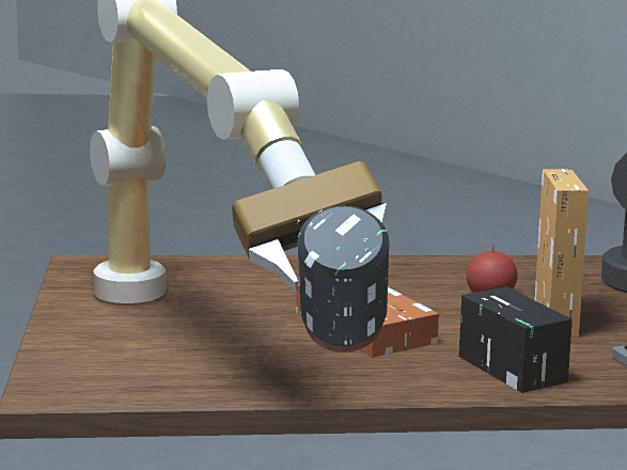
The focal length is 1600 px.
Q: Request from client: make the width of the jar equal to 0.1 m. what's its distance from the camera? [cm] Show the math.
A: True span ≈ 7.7 cm
Edge pixels: (299, 279), (387, 279)
Apparent span = 387 - 299 = 88 px
Distance from the camera = focal length * true span / apparent span = 1600 * 7.7 / 88 = 140.0 cm
